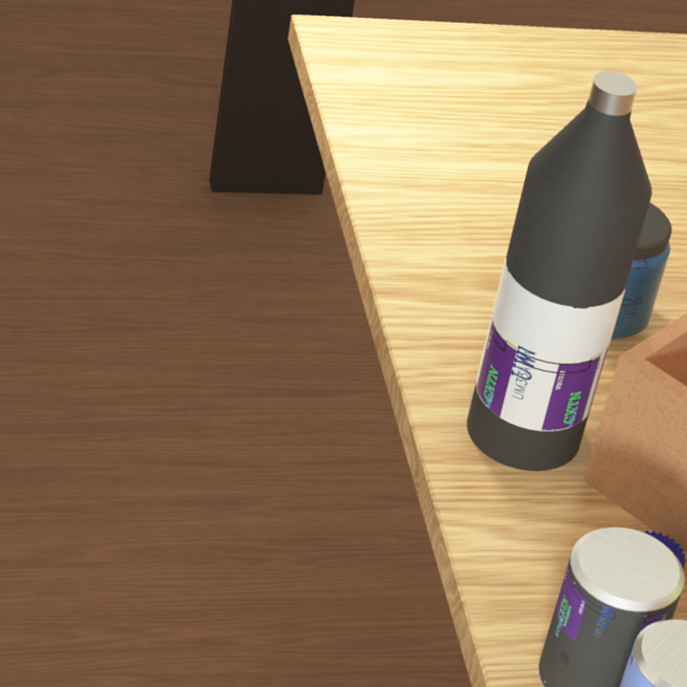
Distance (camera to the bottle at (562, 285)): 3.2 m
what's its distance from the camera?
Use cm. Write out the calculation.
Distance = 320.0 cm (given)
No estimate is needed, so the answer is 320.0 cm.
